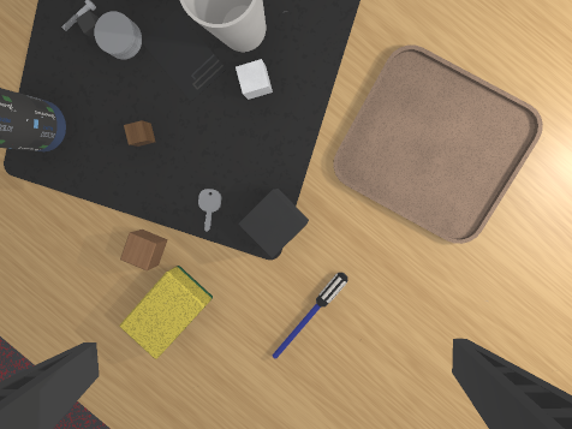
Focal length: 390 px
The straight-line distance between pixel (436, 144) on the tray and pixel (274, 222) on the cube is 196 millimeters.
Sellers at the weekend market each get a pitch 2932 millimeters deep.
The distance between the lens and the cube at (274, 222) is 402 millimeters.
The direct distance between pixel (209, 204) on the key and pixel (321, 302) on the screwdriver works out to 169 millimeters.
